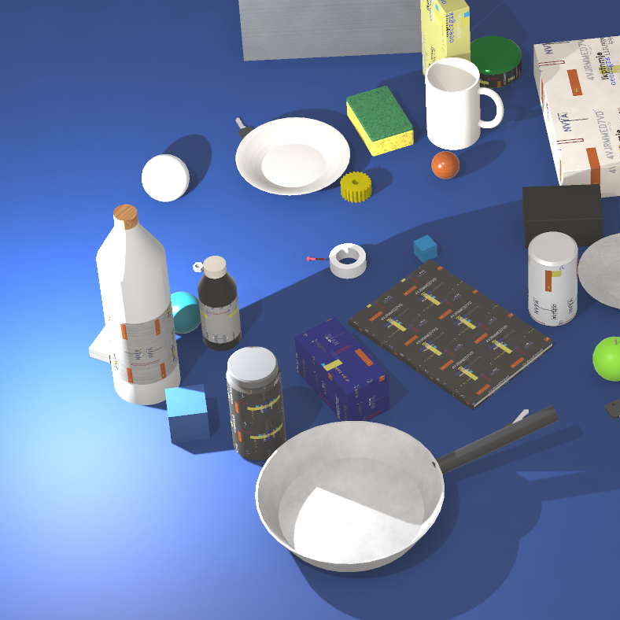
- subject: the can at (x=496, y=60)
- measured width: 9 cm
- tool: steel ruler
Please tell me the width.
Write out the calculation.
Actual span = 9.0 cm, as given
So the width is 9.0 cm.
